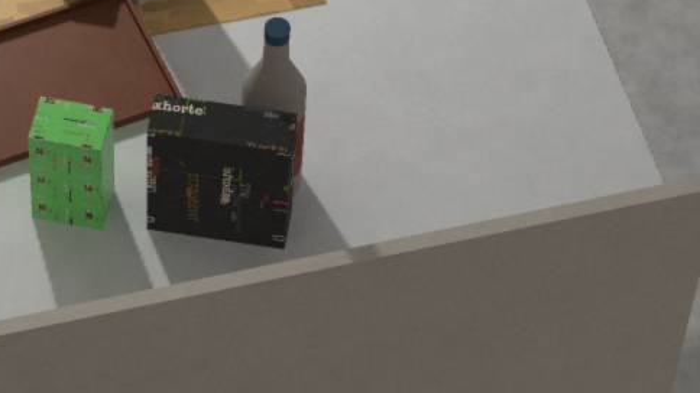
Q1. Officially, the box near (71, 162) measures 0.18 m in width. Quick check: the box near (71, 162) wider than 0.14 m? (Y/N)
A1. Y

